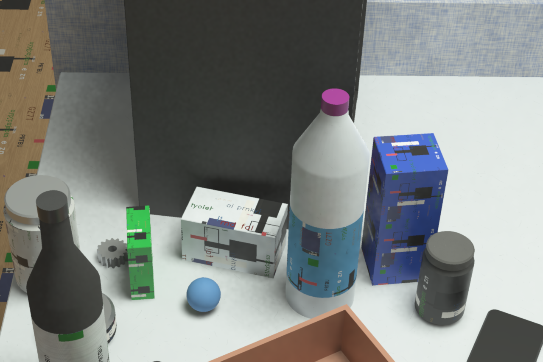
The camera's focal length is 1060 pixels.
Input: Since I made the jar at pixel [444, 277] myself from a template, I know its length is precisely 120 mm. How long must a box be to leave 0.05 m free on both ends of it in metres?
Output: 0.22 m.
